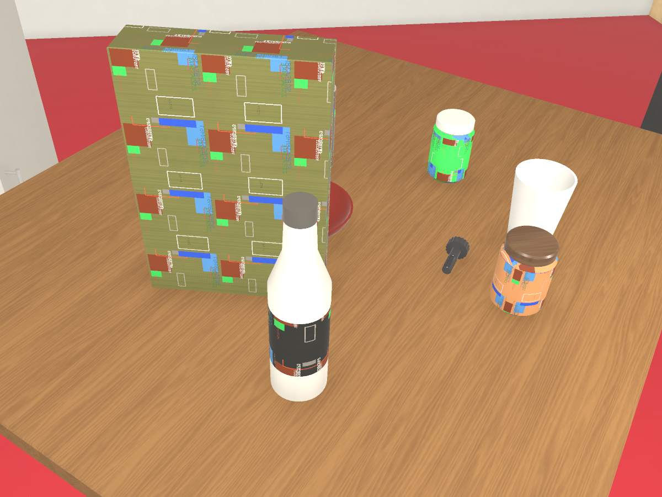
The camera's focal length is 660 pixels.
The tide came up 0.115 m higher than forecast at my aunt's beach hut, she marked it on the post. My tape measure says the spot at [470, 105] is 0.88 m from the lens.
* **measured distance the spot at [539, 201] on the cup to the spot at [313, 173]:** 0.223 m.
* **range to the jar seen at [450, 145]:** 0.7 m.
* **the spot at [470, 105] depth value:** 0.88 m.
